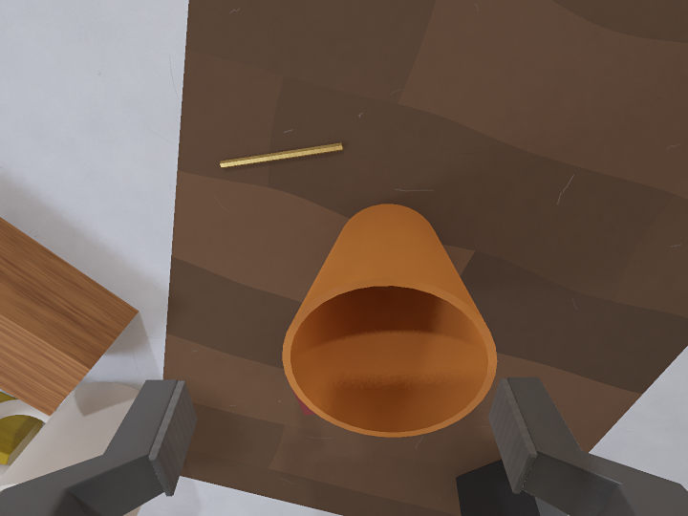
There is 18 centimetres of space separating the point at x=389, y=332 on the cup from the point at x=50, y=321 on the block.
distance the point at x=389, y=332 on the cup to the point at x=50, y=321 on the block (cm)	18
